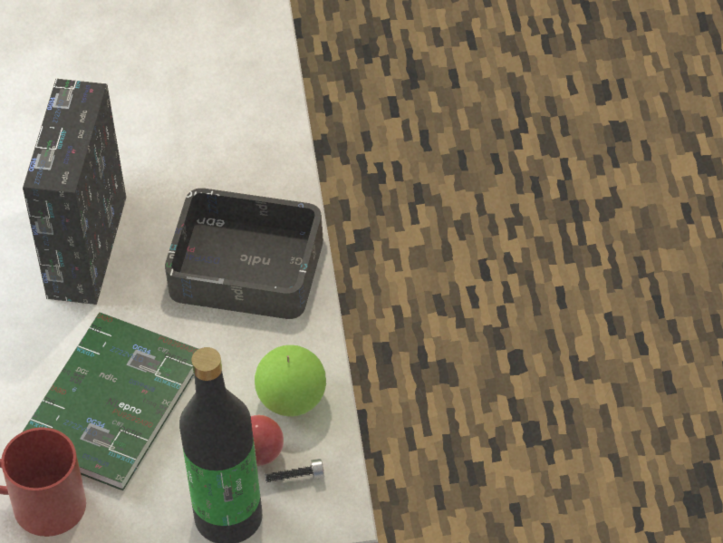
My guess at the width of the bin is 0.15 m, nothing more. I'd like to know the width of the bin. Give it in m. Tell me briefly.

Edge to edge, the bin spans 0.17 m.

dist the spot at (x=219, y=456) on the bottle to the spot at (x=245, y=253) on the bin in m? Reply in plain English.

Straight-line distance, the spot at (x=219, y=456) on the bottle to the spot at (x=245, y=253) on the bin: 0.44 m.

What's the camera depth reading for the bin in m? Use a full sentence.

The camera sees the bin at a depth of 3.27 m.

